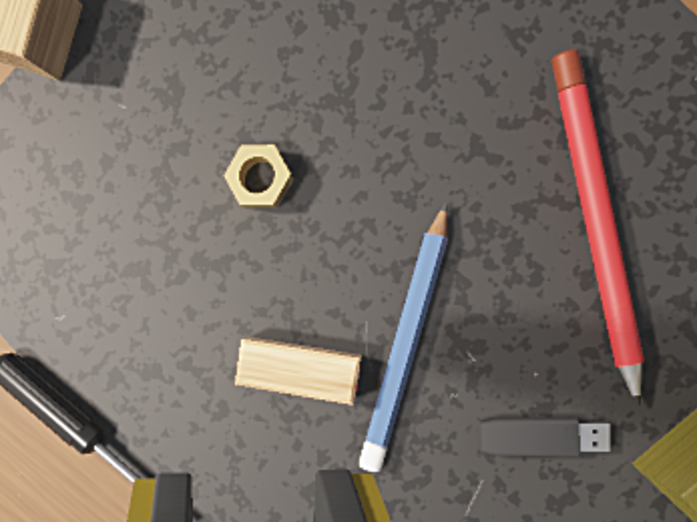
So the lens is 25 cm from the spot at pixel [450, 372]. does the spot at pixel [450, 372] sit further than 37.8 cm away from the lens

no

